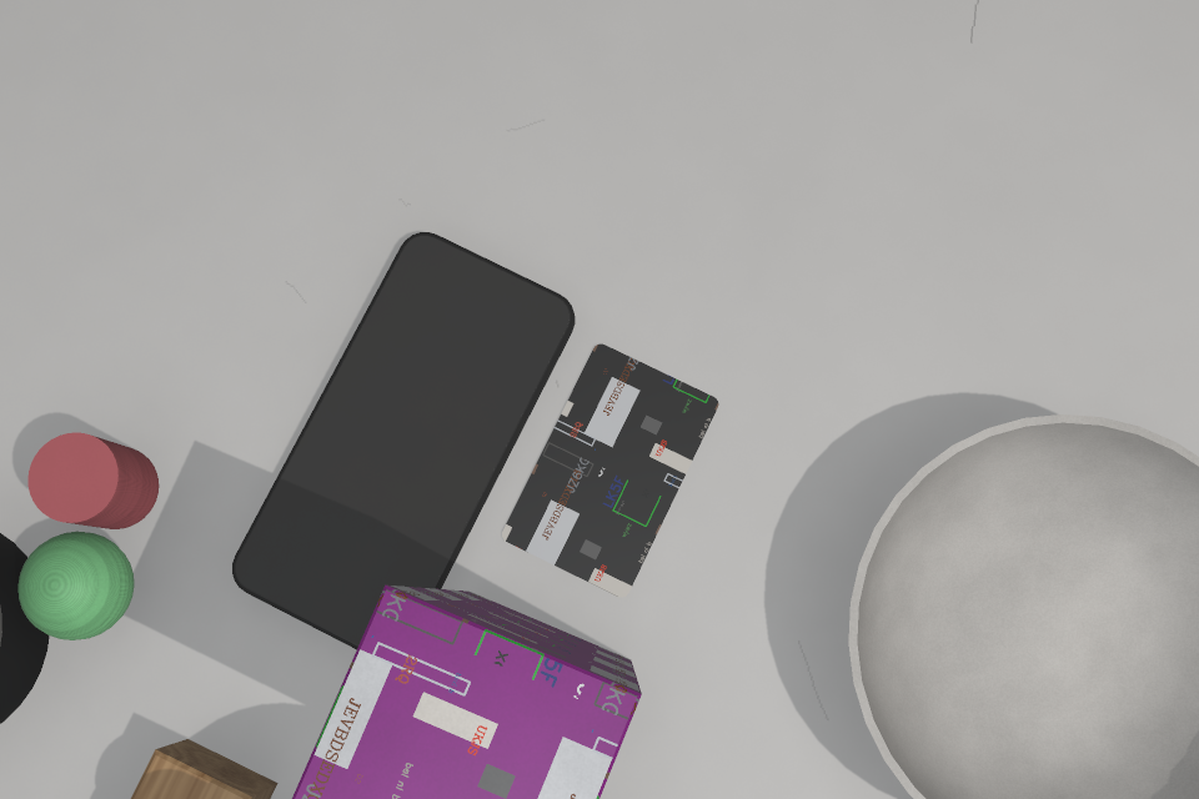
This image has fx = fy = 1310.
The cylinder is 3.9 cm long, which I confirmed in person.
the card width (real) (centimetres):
4.3
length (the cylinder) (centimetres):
3.9
